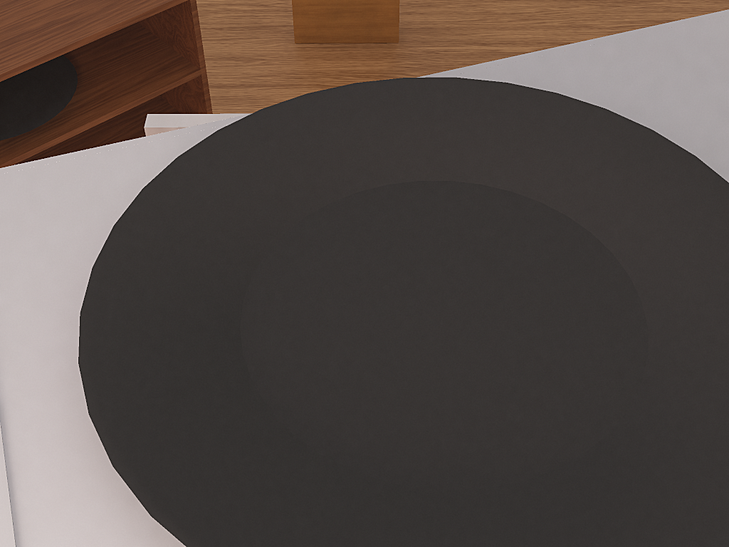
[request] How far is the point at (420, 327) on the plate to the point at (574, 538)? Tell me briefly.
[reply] I get 93 mm.
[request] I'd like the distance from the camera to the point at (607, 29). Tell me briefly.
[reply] About 2723 mm.
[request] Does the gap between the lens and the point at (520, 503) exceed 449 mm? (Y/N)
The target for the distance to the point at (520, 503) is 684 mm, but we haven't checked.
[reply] N
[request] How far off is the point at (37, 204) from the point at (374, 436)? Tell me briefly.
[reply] 172 mm
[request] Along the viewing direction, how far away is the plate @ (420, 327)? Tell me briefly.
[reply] Its depth is about 344 mm.
